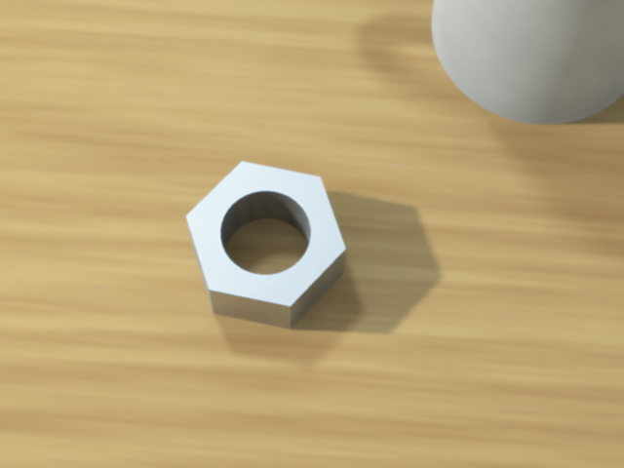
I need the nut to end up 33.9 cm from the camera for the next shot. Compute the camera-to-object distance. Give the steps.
Actual size ≈ 3.9 cm
Edges: (199, 266), (335, 223)
Size in the image = sqrt((335 - 199)^2 + (266 - 223)^2) = 143 px
Focal length ≈ 1420 px
Depth = focal length * actual size / size in the image = 1420 * 3.9 / 143 = 38.7 cm
